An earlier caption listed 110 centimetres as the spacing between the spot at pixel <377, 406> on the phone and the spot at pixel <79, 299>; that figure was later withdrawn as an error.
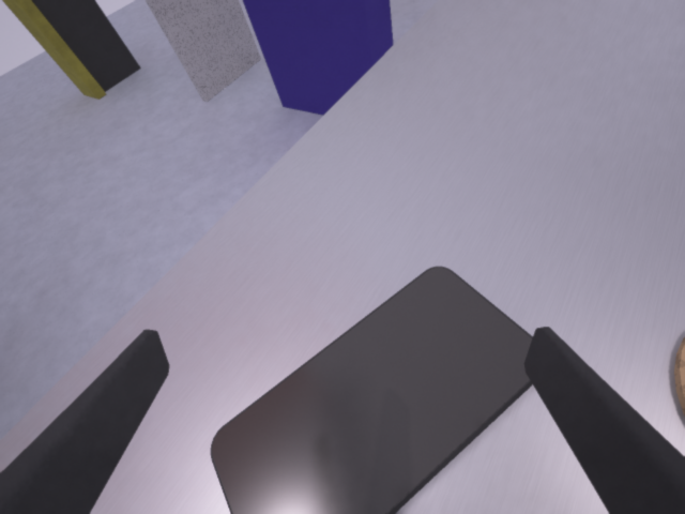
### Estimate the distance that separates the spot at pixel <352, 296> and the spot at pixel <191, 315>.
10.7 centimetres

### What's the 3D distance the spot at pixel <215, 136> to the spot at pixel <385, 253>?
158.8 centimetres

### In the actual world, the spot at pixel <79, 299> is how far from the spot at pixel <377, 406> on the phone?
133.9 centimetres

